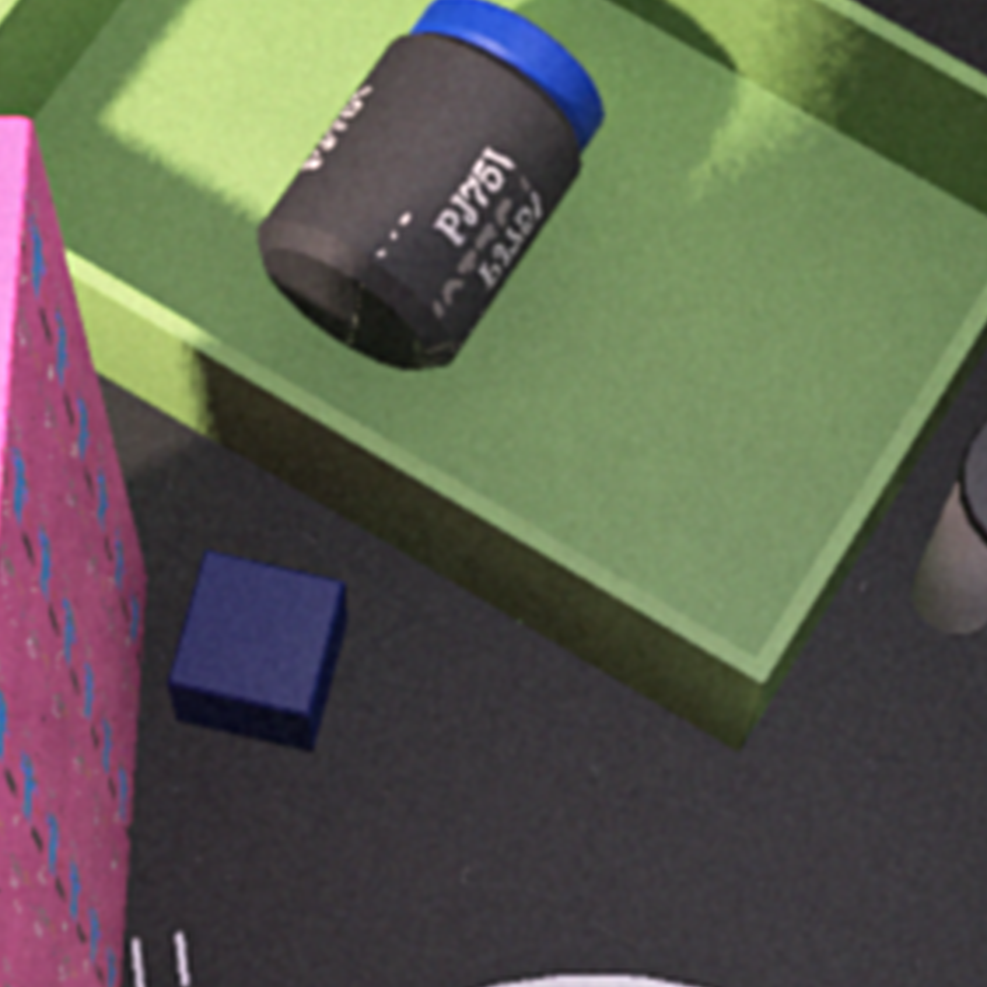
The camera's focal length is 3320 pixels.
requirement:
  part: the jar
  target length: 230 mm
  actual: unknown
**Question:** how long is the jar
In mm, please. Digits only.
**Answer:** 112

